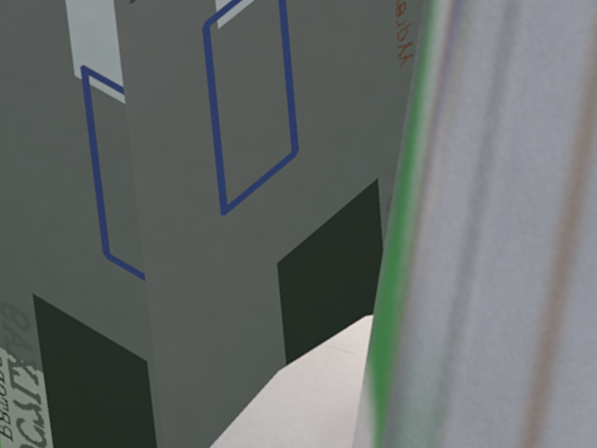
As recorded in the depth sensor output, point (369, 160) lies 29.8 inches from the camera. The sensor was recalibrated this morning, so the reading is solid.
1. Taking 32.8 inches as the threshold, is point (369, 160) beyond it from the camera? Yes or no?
No
